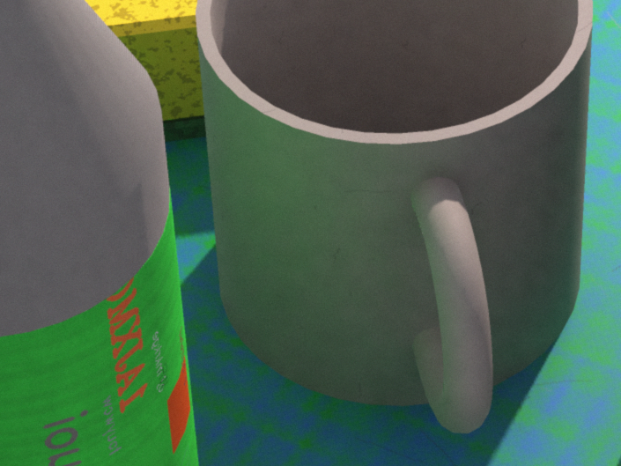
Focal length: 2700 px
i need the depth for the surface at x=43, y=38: About 43.3 centimeters.
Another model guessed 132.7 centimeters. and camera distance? About 43.3 centimeters.
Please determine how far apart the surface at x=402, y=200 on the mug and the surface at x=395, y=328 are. About 3.8 centimeters.
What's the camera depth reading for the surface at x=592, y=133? About 64.5 centimeters.
